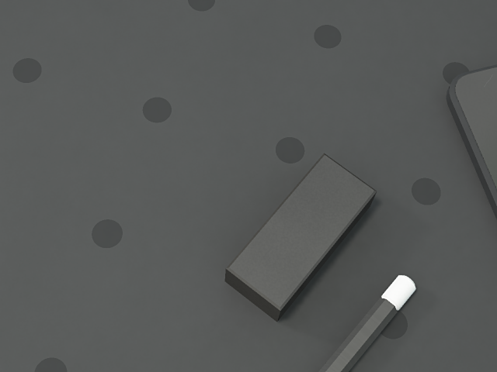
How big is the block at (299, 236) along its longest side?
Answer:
6 cm.
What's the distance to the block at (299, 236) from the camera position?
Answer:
32.7 cm.
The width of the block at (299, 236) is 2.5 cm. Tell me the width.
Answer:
2.5 cm.
